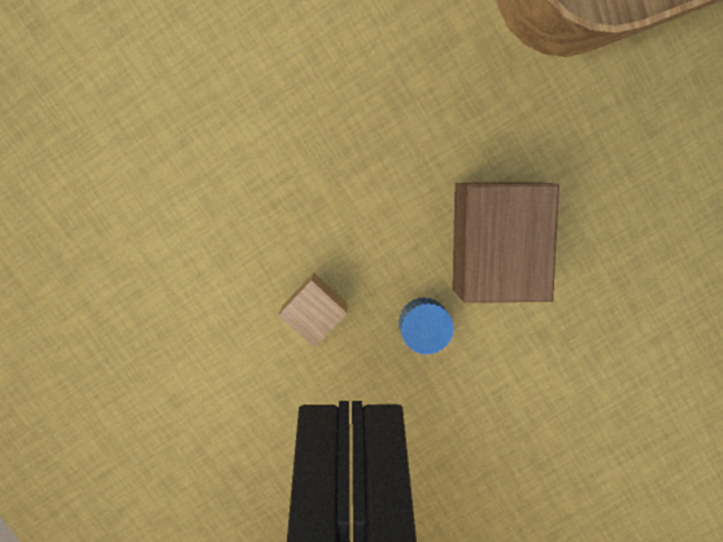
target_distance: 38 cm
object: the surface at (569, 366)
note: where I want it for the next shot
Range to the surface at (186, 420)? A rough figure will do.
Somewhere near 31 cm.

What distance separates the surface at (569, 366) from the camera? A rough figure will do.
31 cm, roughly.

